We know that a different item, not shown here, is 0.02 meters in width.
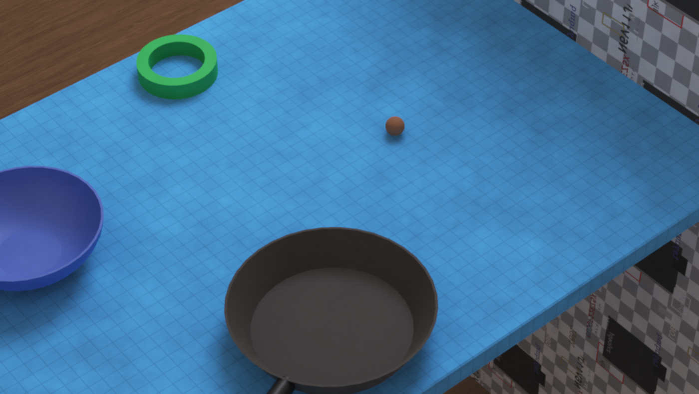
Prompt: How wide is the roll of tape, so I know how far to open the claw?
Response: Probably around 0.1 meters.

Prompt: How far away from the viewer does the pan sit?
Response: Roughly 1.8 meters from the viewpoint.

